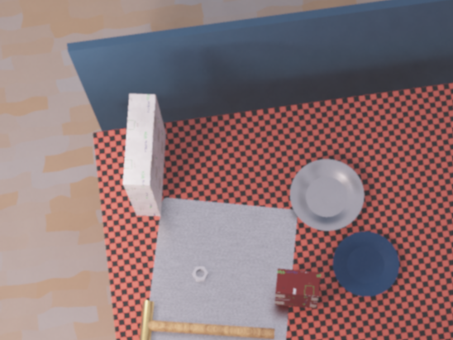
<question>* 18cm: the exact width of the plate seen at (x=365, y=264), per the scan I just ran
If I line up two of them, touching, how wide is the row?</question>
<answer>36cm</answer>
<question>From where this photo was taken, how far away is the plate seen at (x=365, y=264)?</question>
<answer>322cm</answer>
